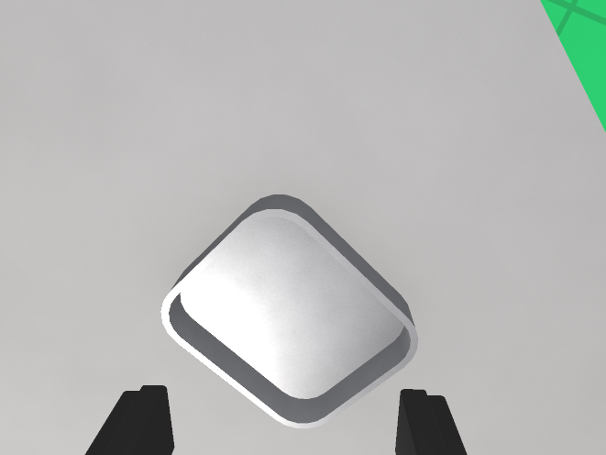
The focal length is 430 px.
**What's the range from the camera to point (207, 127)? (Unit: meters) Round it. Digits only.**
0.17

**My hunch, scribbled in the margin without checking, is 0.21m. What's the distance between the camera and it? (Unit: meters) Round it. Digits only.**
0.17

